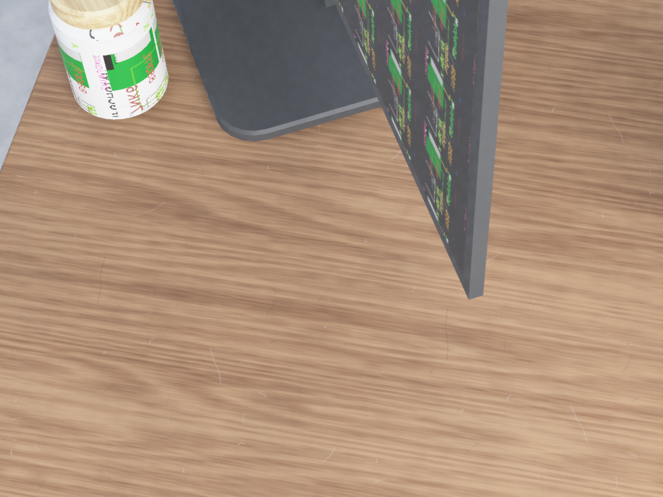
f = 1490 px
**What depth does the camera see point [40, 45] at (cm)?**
Looks like 214.6 cm.

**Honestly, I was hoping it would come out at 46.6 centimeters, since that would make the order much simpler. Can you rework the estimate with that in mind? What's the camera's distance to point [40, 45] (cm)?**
Roughly 214.6 cm.

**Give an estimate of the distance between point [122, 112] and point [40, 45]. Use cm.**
My estimate is 128.1 cm.

